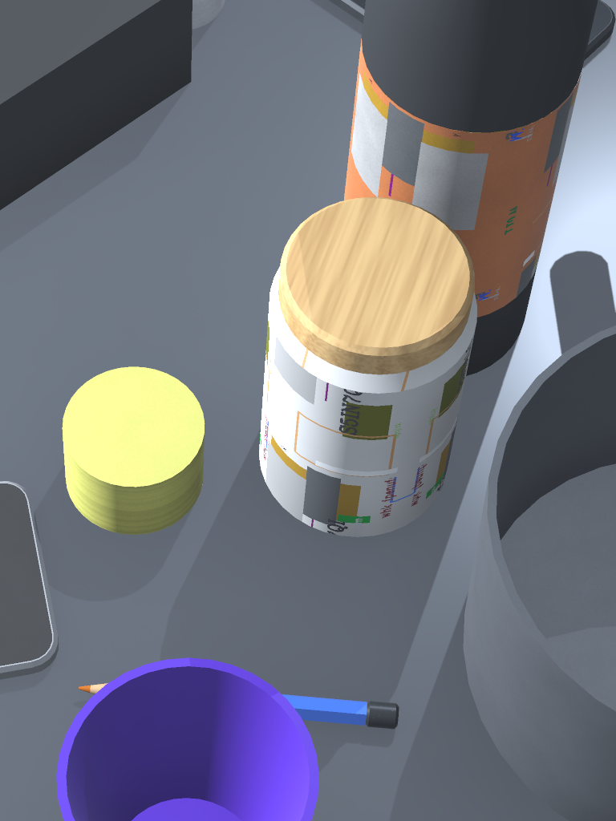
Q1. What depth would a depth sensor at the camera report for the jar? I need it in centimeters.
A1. About 76.6 cm from the camera.

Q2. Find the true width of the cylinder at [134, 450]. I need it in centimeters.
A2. 5 cm wide.

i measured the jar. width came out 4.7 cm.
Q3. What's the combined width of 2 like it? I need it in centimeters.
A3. That comes to 9.4 cm.

